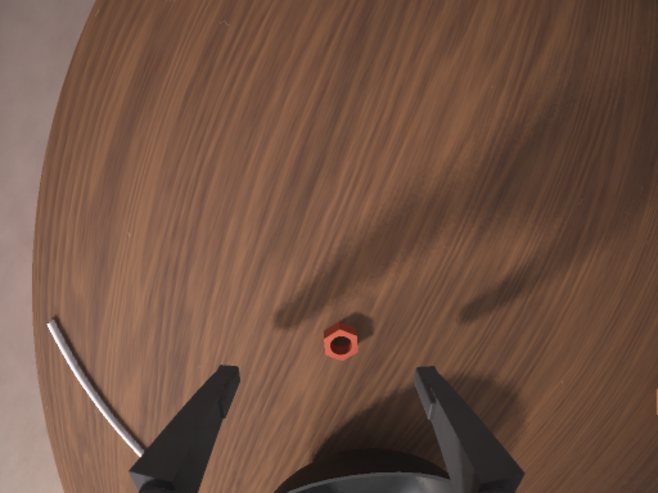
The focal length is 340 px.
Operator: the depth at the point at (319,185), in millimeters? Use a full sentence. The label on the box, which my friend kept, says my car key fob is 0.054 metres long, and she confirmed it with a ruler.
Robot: The range from the camera to the point at (319,185) is 150 mm.
